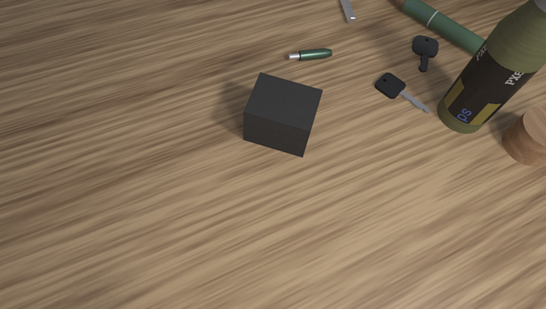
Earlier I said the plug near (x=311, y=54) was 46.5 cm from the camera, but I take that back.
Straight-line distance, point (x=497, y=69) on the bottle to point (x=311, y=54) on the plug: 15.9 cm.
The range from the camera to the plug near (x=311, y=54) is 36.7 cm.
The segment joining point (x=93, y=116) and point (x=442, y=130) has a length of 30.8 cm.
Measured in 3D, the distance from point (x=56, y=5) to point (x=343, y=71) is 29.7 cm.
